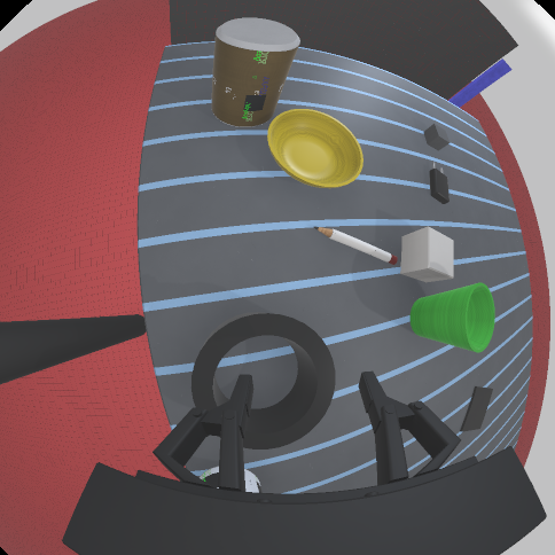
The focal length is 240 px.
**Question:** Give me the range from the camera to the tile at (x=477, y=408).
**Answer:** 262 millimetres

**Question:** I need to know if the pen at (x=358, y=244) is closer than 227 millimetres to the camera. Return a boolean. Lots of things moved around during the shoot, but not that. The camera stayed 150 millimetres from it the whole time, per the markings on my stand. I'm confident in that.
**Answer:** True

